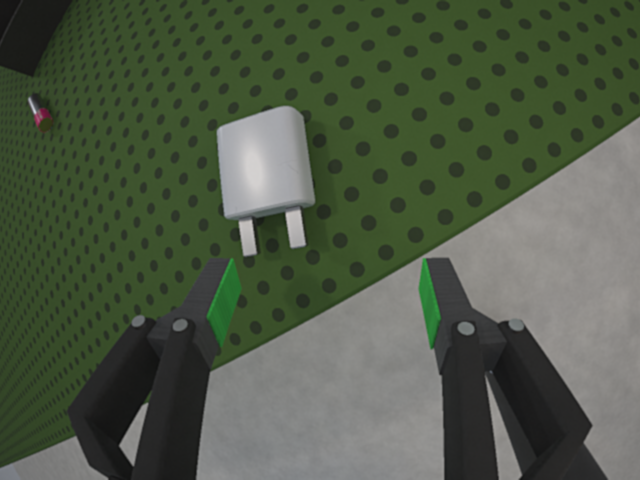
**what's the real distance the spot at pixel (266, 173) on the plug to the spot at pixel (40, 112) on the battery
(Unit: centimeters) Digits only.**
23.7

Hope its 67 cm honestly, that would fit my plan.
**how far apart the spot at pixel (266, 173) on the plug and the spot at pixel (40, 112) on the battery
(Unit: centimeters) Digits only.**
23.7

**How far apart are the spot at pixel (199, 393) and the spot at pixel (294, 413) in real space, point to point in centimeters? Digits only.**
106.9

